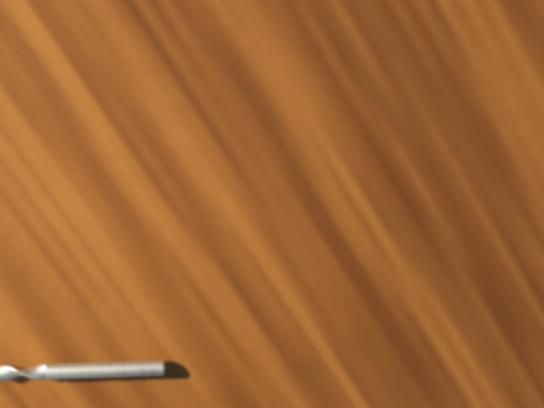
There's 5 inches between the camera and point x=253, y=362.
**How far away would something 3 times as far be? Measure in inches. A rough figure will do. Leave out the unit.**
15

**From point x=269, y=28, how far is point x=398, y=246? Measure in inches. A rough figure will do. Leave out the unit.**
2

